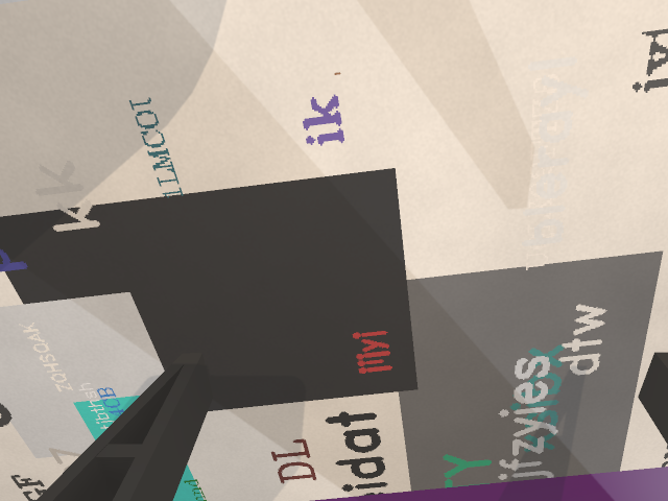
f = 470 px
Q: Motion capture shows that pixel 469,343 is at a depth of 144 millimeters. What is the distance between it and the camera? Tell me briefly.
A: 144 millimeters from the camera.
